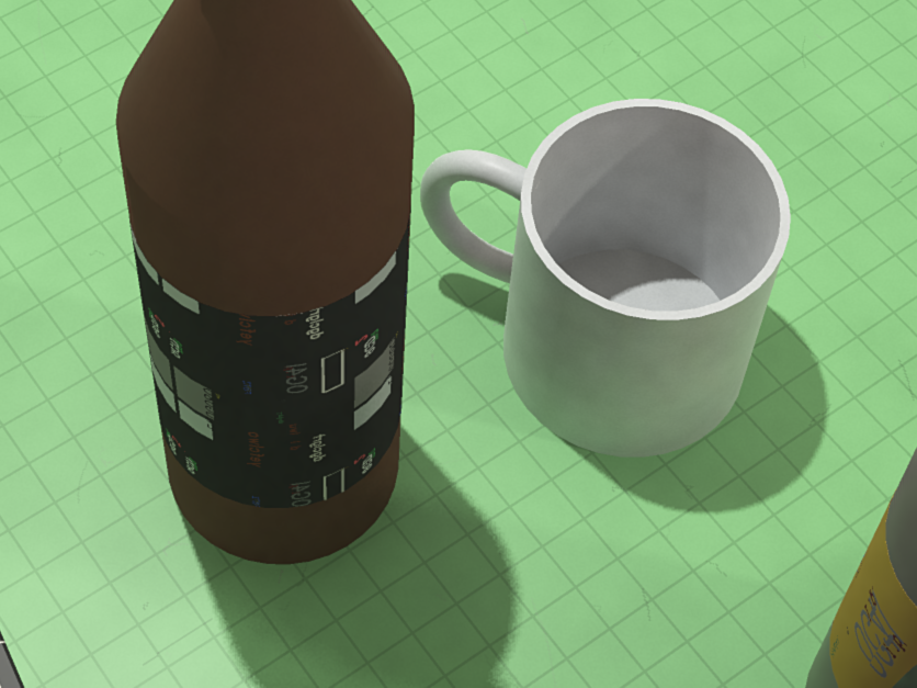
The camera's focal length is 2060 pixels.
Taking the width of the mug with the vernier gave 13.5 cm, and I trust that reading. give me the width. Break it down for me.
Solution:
True size ≈ 13.5 cm (as stated)
Answer: 13.5 cm
